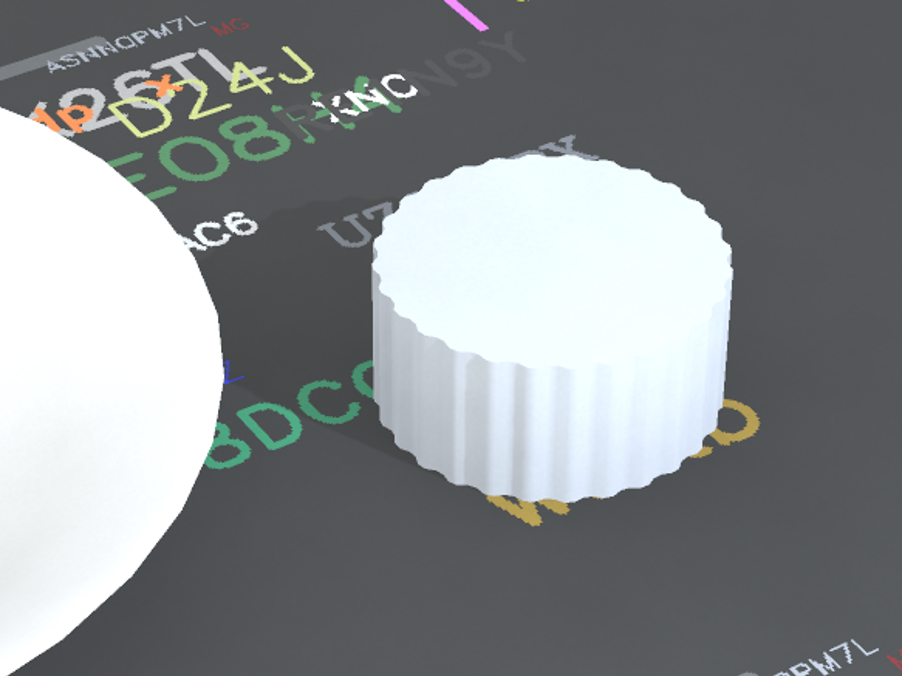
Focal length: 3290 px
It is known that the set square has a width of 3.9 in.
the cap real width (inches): 2
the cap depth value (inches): 20
